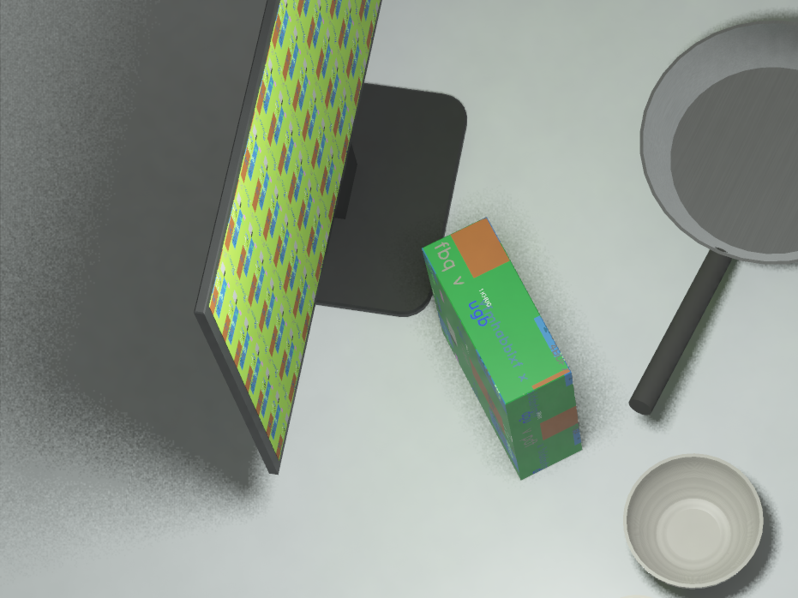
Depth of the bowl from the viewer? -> 2.5 meters
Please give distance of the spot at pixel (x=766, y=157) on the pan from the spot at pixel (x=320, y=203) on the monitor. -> 0.43 meters
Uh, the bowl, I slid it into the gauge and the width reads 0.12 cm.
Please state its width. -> Roughly 0.12 meters. The 0.12 cm figure must have the wrong number or unit.
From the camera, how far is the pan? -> 2.62 meters
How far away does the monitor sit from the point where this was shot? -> 2.44 meters
